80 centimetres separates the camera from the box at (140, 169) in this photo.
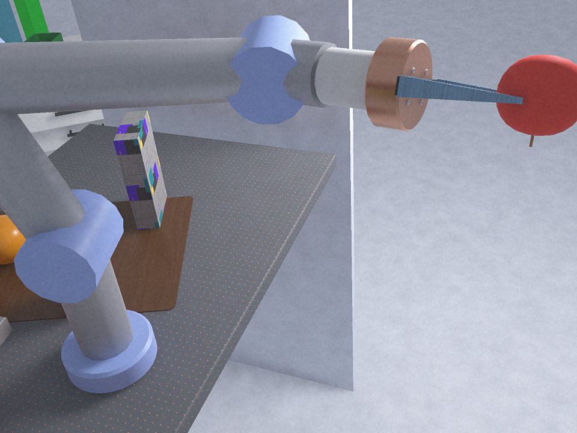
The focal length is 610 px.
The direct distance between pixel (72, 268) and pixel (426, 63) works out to 35 centimetres.
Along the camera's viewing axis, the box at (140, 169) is 80 centimetres out.
